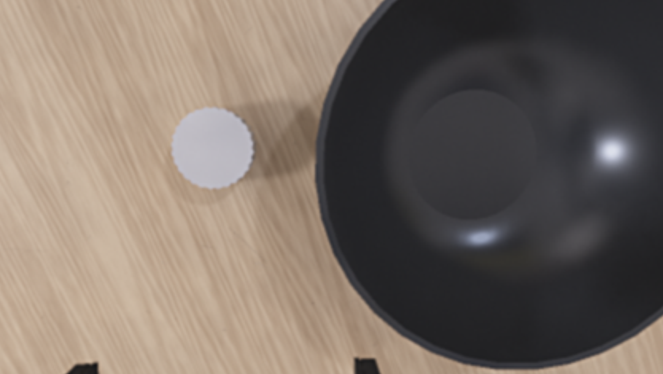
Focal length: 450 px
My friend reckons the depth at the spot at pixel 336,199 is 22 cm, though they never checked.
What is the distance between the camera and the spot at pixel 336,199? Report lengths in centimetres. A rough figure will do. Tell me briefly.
18 cm from the camera.
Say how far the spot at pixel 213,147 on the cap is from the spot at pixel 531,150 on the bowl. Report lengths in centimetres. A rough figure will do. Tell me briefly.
The distance is about 15 cm.
